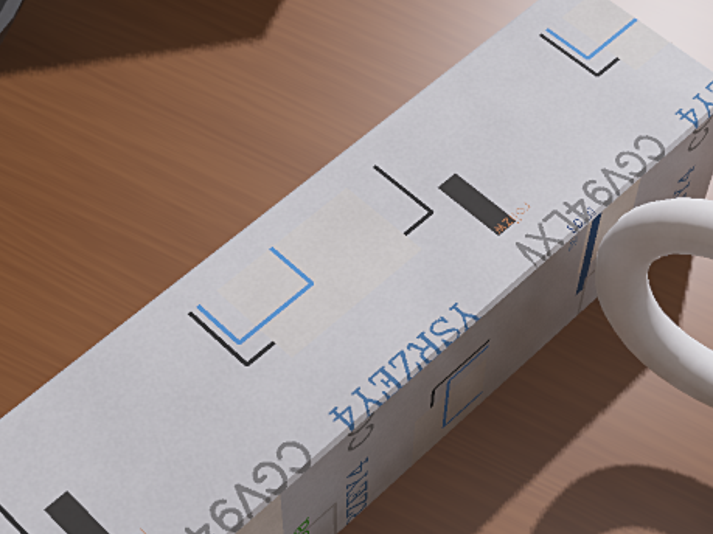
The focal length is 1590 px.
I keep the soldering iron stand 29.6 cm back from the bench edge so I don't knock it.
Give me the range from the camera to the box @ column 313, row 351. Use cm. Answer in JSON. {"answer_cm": 28.9}
